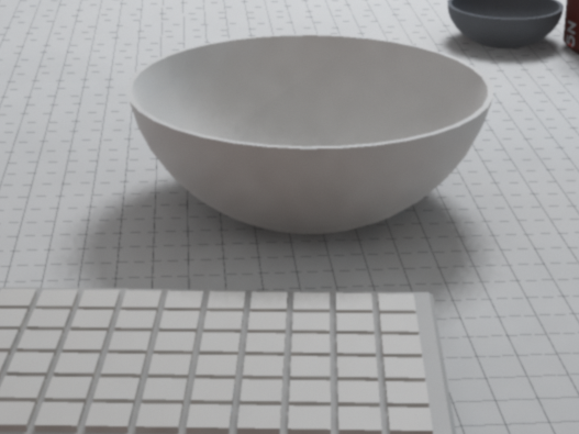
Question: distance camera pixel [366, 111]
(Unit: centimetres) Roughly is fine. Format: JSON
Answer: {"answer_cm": 77}

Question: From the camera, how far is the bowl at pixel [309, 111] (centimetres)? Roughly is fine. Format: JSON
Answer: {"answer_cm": 78}

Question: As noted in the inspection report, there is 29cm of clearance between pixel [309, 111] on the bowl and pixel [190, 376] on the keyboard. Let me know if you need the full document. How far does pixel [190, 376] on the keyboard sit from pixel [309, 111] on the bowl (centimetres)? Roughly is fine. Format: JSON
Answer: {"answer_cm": 29}

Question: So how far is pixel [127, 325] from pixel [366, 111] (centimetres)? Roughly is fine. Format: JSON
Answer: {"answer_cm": 27}

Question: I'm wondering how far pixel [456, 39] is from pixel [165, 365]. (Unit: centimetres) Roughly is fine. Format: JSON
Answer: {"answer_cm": 56}

